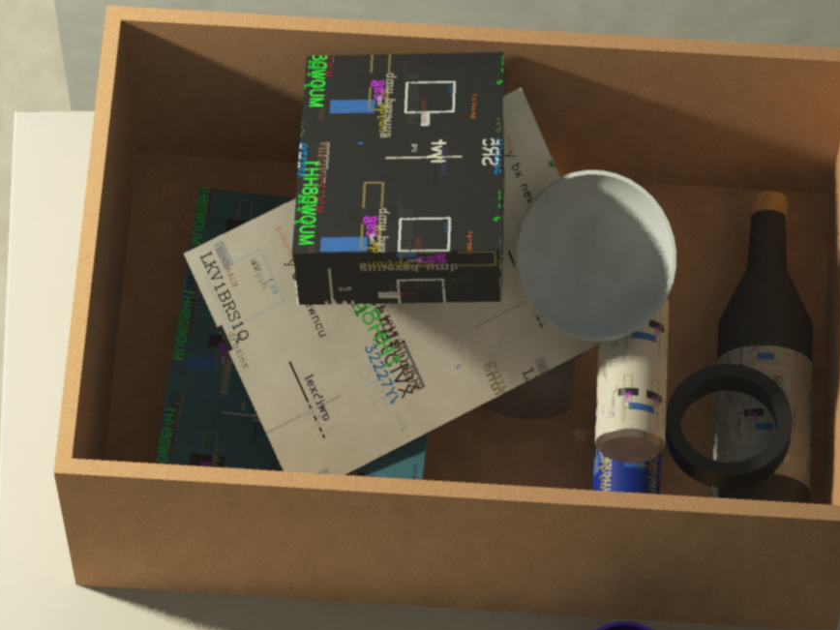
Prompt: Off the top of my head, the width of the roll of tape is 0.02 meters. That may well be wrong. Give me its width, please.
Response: 0.1 meters.

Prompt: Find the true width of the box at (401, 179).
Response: 0.16 meters.

